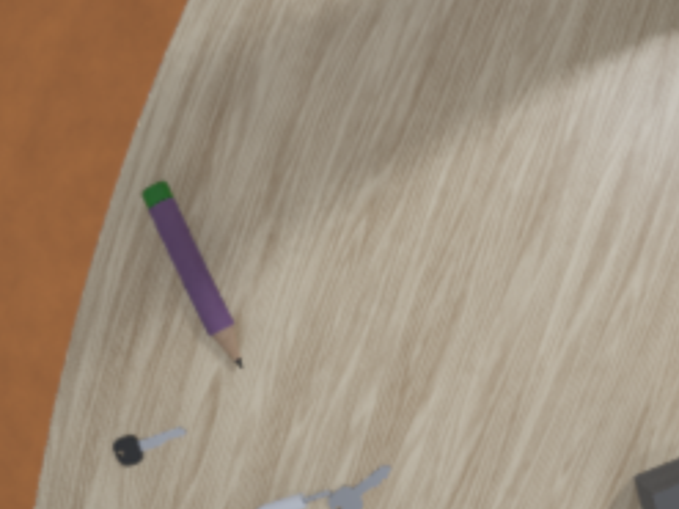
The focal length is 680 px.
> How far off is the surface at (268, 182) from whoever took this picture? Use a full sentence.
The distance from the camera to the surface at (268, 182) is 399 mm.
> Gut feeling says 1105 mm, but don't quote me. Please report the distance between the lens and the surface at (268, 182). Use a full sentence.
The distance from the camera to the surface at (268, 182) is 399 mm.
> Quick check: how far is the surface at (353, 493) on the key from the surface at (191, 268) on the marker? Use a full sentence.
Measured point to point, the surface at (353, 493) on the key and the surface at (191, 268) on the marker are 165 mm apart.
